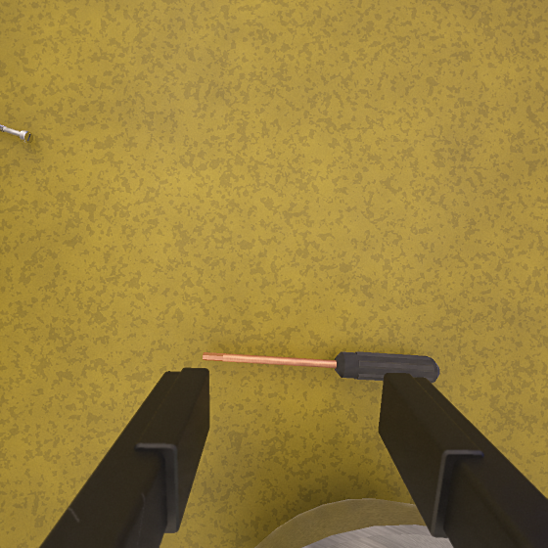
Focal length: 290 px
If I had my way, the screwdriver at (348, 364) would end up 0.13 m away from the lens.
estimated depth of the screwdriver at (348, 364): 0.138 m
